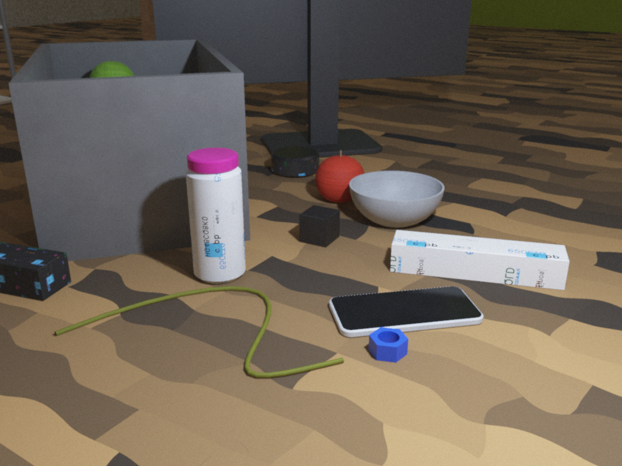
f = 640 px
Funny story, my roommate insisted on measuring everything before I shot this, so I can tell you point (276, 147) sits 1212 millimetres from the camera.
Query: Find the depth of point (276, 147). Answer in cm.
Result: 121.2 centimetres.
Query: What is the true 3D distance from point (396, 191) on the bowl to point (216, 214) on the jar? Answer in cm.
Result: Straight line: 34.6 centimetres.
